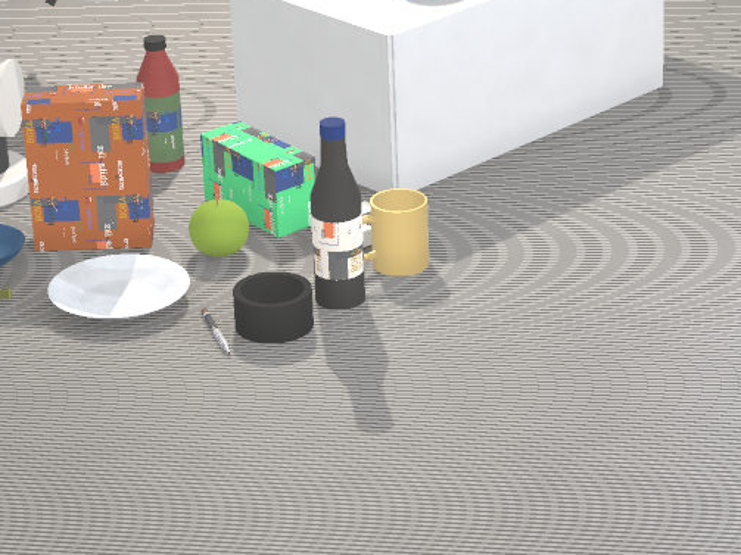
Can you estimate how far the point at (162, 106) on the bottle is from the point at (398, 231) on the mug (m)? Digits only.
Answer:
0.46
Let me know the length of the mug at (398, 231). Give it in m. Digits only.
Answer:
0.11
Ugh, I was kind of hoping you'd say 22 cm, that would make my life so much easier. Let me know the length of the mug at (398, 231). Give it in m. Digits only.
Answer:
0.11
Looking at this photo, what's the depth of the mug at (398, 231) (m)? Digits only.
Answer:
2.88
